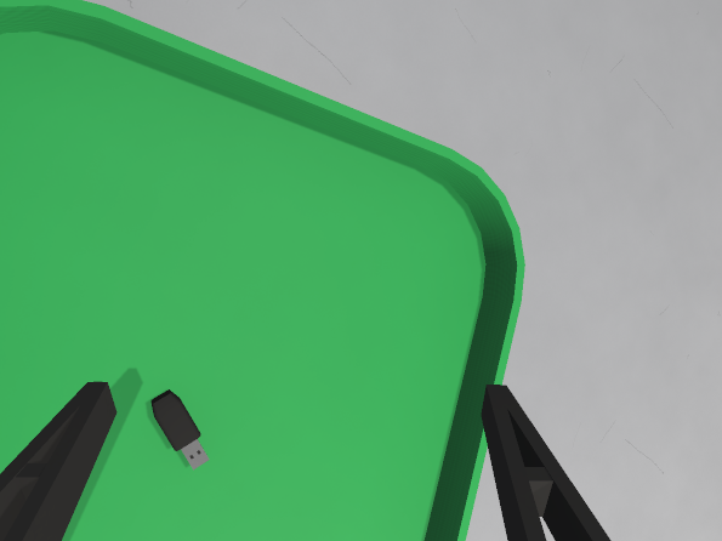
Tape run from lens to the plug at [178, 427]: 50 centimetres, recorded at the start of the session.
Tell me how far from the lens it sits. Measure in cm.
50 centimetres
